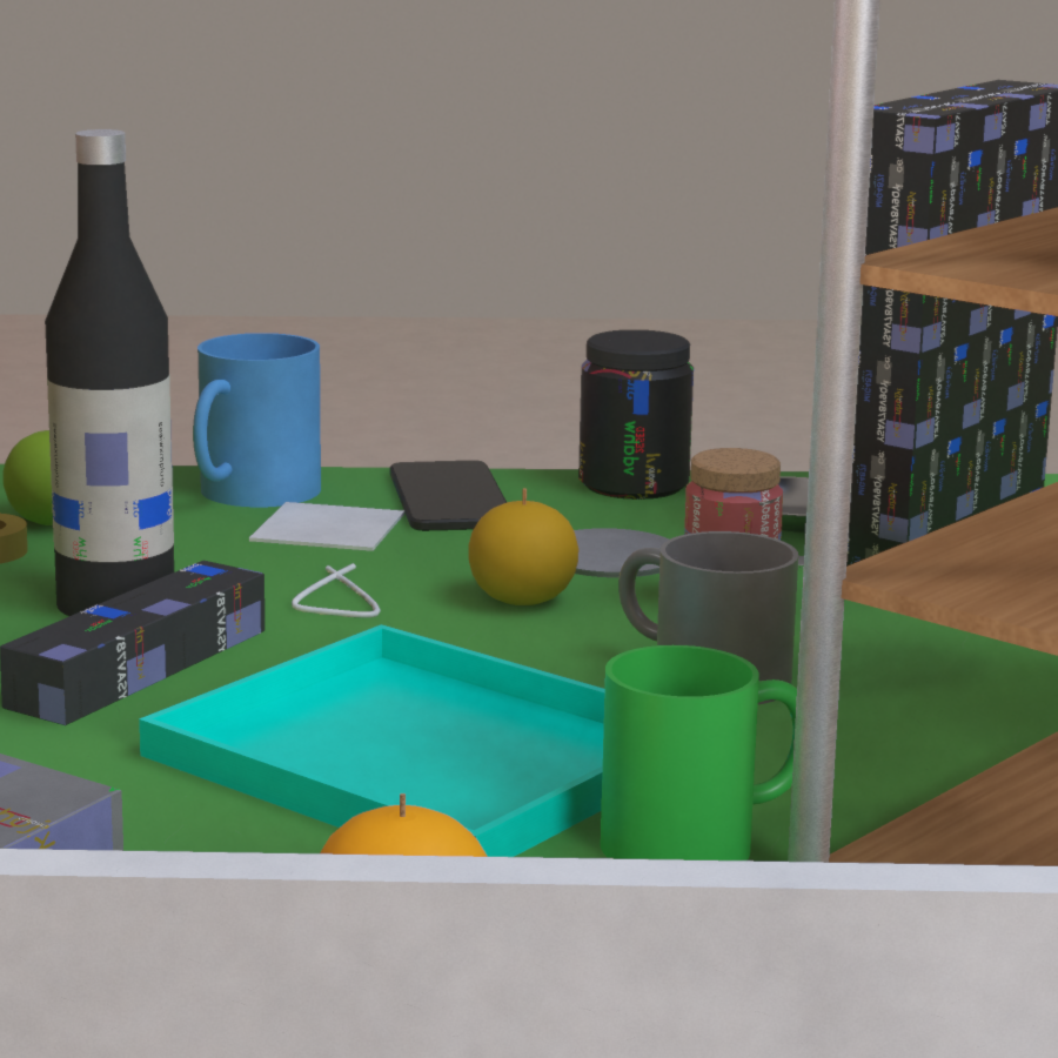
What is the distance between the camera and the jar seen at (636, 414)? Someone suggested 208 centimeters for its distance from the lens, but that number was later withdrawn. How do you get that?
Actual size ≈ 12.5 cm
Opposite edges: (634, 499), (638, 329)
Apparent size = √((638 − 634)² + (499 − 329)²) = 170 px
Focal length ≈ 2460 px
Depth = focal length × actual size ÷ apparent size = 2460 × 12.5 ÷ 170 = 180.9 cm
